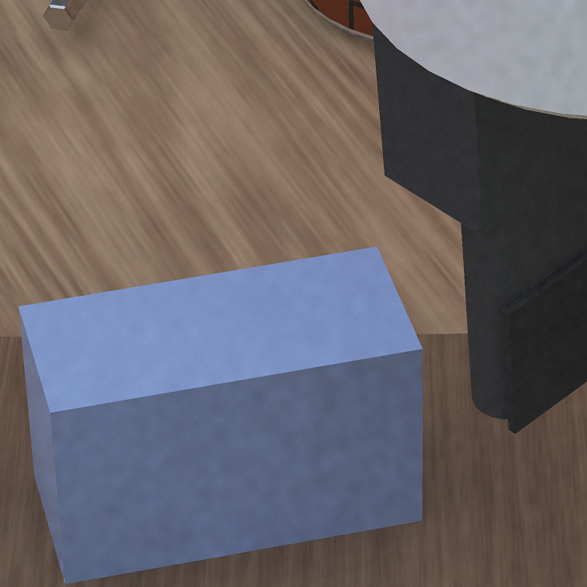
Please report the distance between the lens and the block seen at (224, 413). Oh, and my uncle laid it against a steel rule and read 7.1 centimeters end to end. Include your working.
Real span ≈ 7.1 cm, as given
Endpoints: (31, 447), (422, 381)
Span in pixels = √((422 - 31)² + (447 - 381)²) = 397 px
Focal length ≈ 3340 px
Depth = focal length × real span / span in pixels = 3340 × 7.1 / 397 = 59.7 cm
